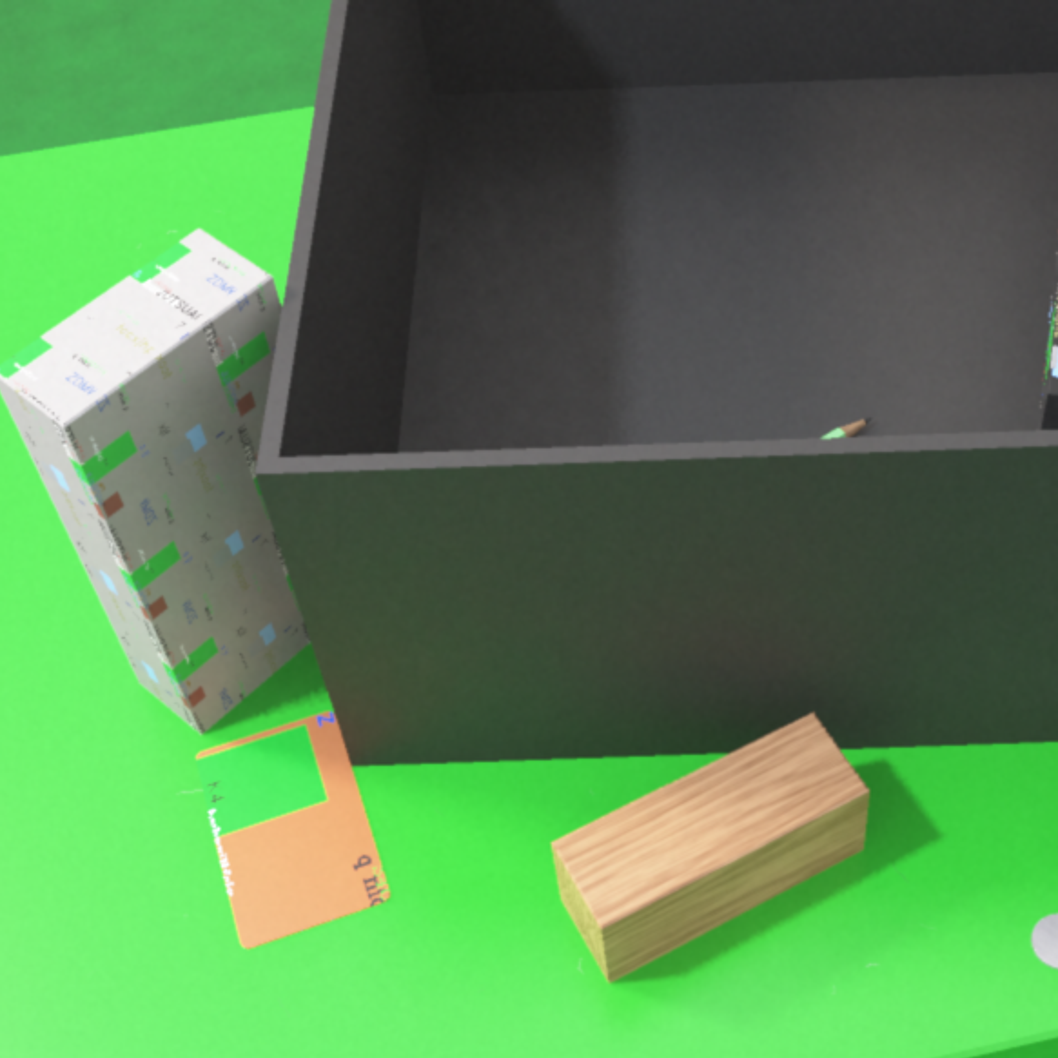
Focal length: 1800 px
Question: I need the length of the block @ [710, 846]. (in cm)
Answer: Approximately 10.9 cm

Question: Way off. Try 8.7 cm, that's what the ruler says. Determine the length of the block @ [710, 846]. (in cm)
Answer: 8.7 cm

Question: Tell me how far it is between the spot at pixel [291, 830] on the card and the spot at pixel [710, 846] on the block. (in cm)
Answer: Approximately 13 cm

